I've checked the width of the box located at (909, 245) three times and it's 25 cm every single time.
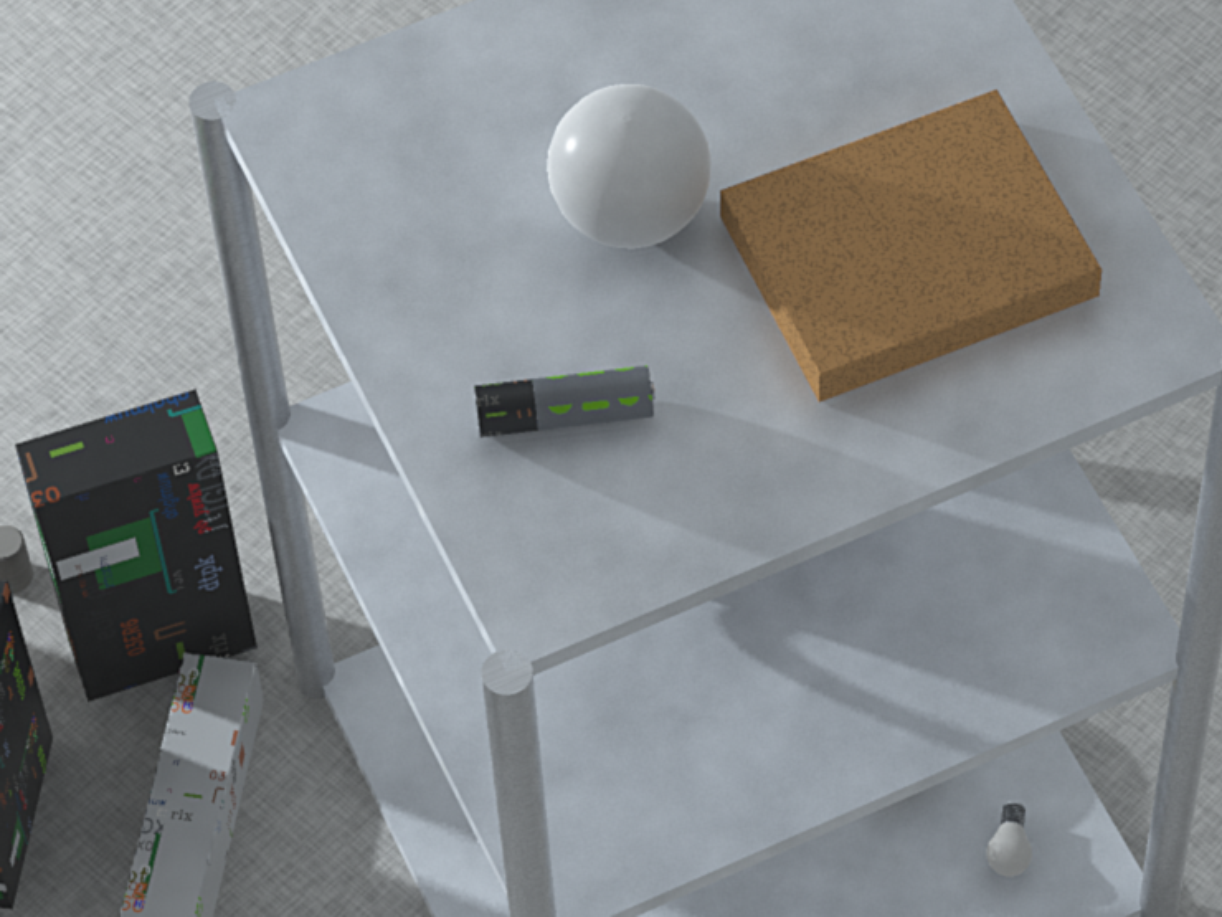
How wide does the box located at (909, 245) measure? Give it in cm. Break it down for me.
True size = 25.0 cm (given)
So the width is 25.0 cm.
